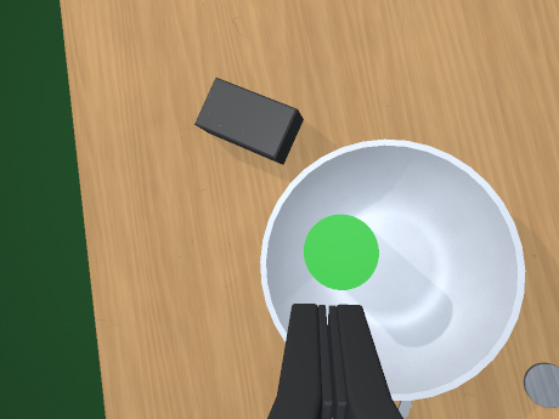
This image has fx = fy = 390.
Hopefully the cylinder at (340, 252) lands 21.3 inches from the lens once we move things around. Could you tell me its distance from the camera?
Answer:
~6.7 inches
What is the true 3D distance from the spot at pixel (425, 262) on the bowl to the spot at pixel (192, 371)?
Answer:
~5.7 inches
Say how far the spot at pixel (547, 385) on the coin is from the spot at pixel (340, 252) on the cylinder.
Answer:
~4.9 inches
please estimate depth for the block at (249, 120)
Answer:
~8.1 inches
